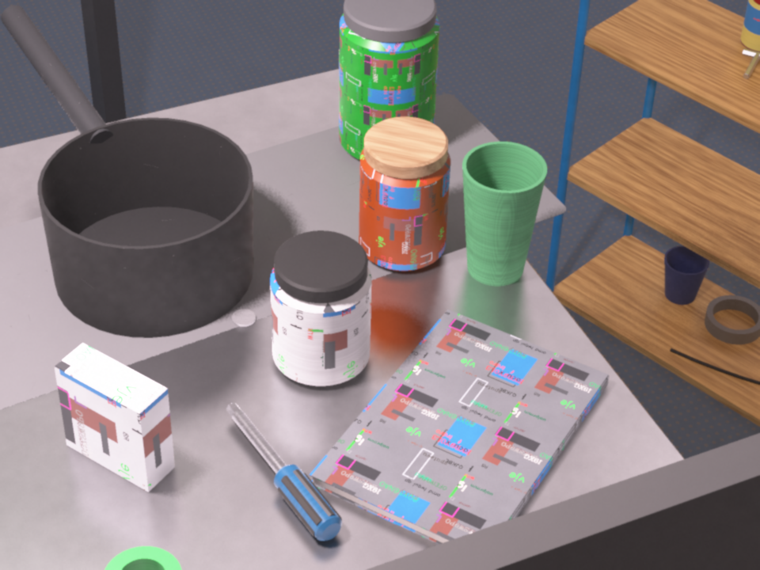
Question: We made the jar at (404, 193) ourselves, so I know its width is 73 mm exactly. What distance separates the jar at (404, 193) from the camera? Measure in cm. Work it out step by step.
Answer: Physical size ≈ 7.3 cm (from the question)
Edge pixels: (360, 192), (448, 195)
Size in the image = √((448 − 360)² + (195 − 192)²) = 88 px
Focal length ≈ 1590 px
Depth = focal length × physical size ÷ size in the image = 1590 × 7.3 ÷ 88 = 131.9 cm
